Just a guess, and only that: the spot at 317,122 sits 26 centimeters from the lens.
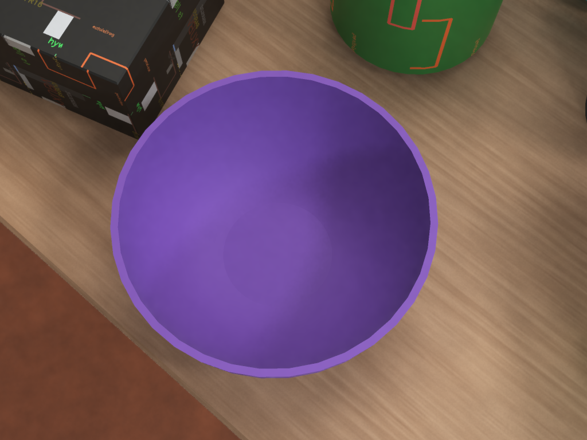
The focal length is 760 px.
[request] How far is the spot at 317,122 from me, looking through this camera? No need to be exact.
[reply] 34 centimeters.
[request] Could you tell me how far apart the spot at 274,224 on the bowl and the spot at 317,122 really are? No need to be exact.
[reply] 5 centimeters.
